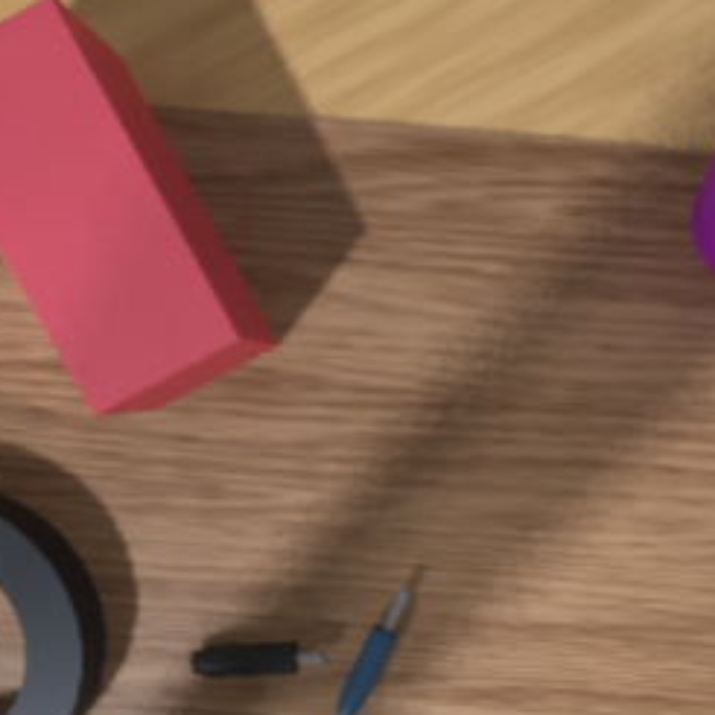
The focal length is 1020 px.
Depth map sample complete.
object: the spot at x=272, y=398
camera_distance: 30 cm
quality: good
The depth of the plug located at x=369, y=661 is 29 cm.
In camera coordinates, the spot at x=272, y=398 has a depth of 30 cm.
